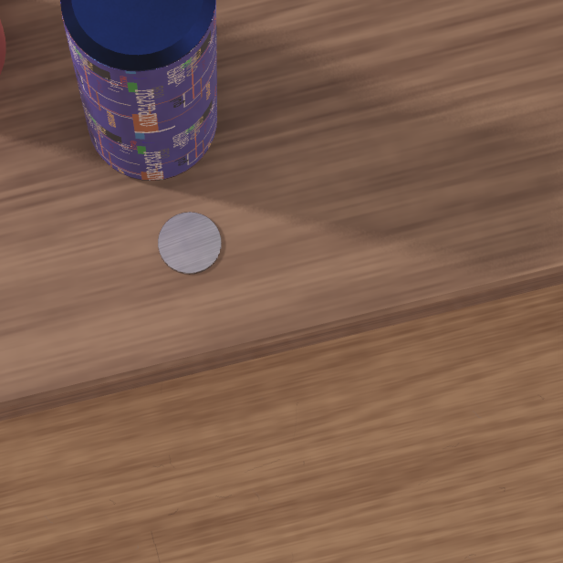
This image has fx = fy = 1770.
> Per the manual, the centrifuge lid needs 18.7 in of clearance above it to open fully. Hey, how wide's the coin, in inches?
1
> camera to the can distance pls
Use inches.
23.8
